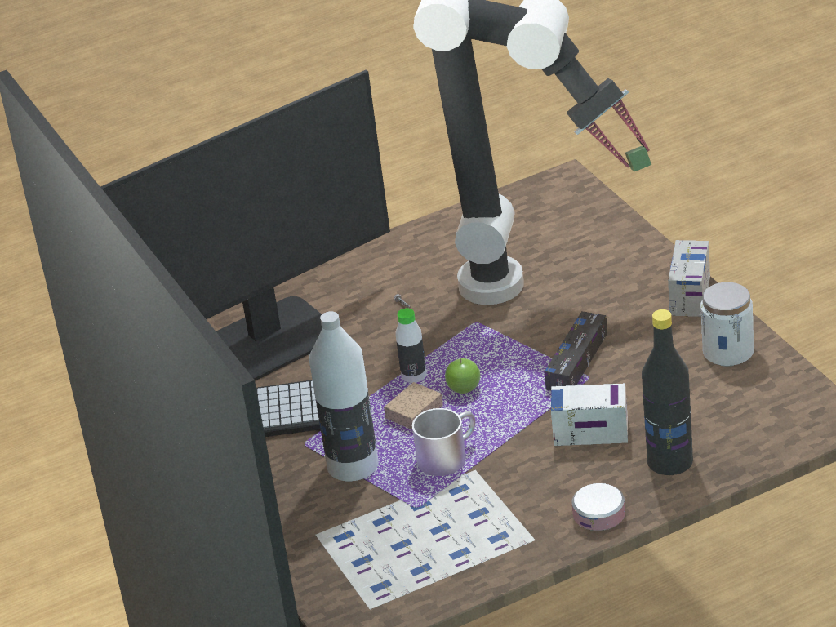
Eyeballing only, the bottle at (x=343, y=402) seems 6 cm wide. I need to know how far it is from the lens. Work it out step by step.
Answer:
Real size ≈ 8.6 cm
Opposite edges: (316, 400), (367, 392)
Apparent size = √((367 - 316)² + (400 - 392)²) = 52 px
Focal length ≈ 2410 px
Distance from the camera = focal length × real size / apparent size = 2410 × 8.6 / 52 = 398.6 cm
